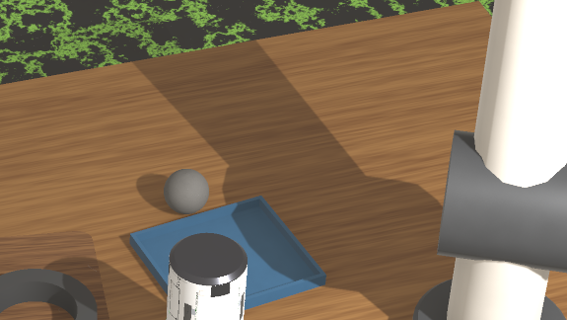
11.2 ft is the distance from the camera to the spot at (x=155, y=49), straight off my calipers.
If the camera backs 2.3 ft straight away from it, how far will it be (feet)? 13.5 ft
